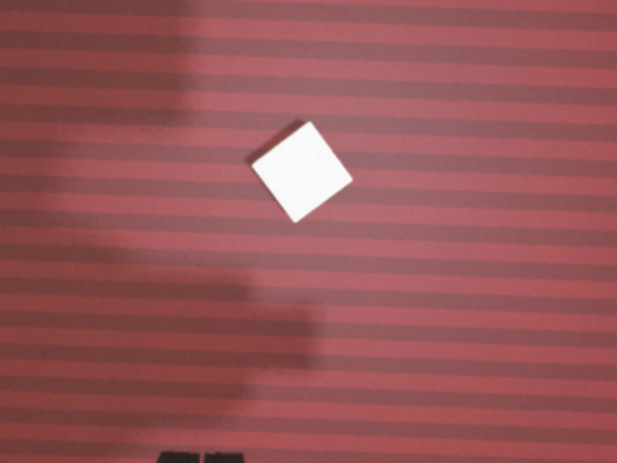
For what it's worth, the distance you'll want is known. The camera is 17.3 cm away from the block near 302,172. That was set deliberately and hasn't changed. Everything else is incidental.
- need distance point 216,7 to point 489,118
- 7.7 cm
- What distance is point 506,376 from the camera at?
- 20.1 cm
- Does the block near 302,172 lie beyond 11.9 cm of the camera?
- yes
